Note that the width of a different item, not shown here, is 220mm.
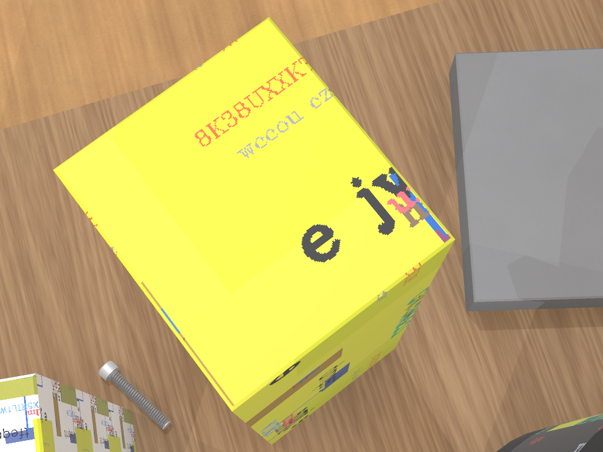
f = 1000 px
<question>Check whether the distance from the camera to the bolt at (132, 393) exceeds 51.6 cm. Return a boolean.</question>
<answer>false</answer>
